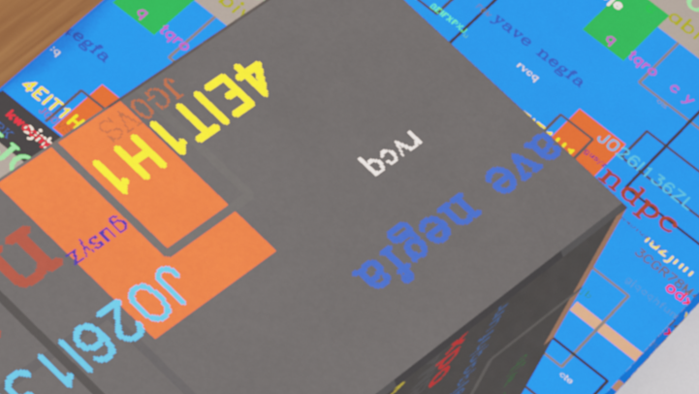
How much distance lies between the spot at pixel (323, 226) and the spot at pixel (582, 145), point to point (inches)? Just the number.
11.4

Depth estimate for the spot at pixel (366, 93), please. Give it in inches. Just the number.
23.5

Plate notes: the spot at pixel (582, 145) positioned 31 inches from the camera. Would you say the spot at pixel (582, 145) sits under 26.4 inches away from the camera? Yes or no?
No.

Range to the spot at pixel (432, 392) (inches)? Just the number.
21.1

